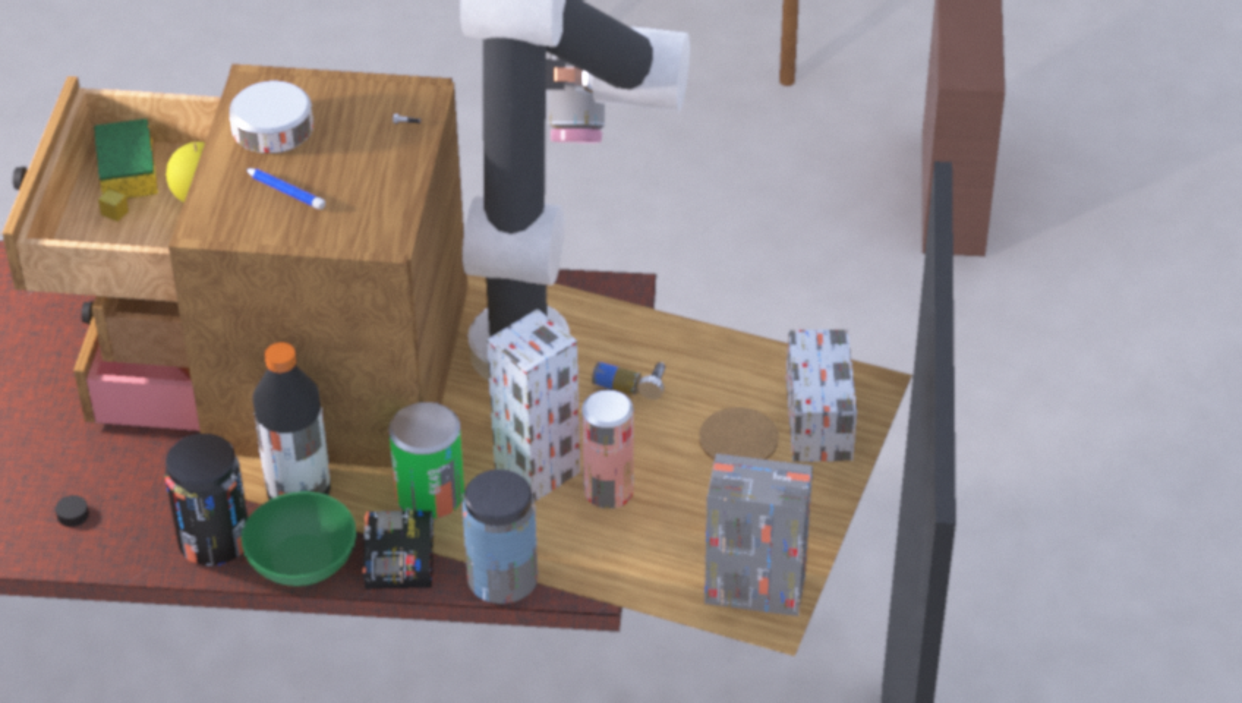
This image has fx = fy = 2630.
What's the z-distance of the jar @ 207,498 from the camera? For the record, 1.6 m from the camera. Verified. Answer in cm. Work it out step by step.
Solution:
Depth ≈ 160.0 cm (from the question)
No estimate is needed, so the answer is 160.0 cm.
